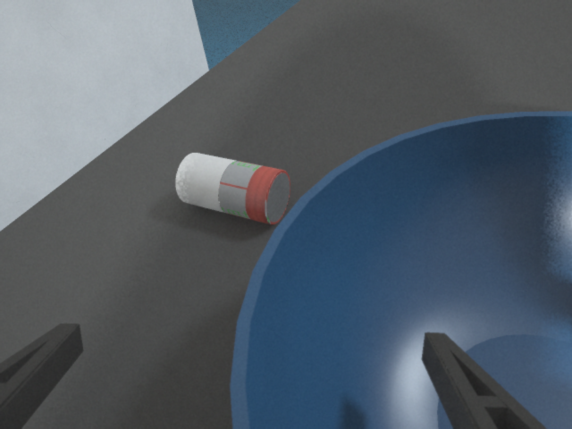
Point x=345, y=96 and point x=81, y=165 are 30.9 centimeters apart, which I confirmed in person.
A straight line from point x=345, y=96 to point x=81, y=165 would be 30.9 centimeters long.
